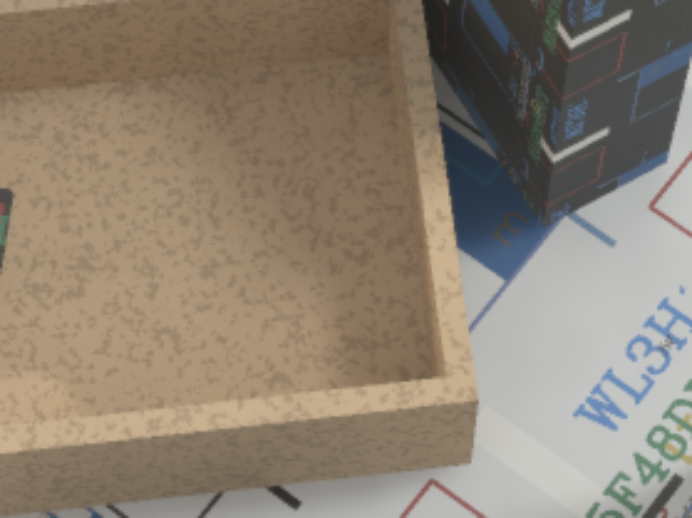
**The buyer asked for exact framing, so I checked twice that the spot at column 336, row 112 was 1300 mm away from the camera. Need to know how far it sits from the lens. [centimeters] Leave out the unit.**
130

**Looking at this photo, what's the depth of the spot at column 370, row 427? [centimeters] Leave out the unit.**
118.2

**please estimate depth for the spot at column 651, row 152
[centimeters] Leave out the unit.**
127.1

